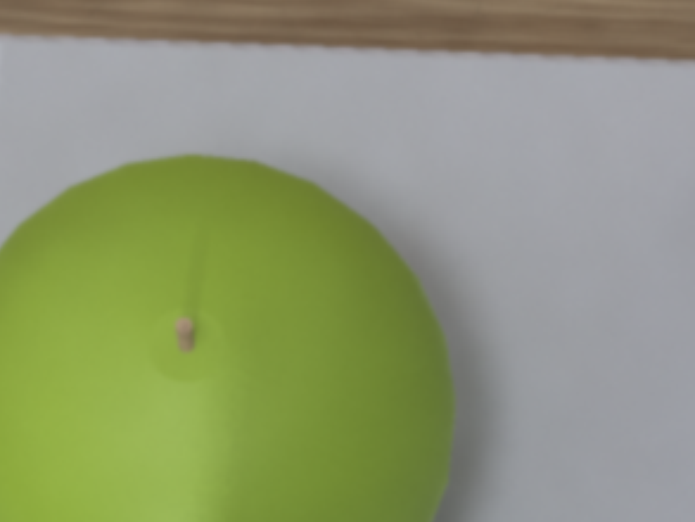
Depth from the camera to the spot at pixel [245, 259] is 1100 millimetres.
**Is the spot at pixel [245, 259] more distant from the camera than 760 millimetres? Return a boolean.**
True

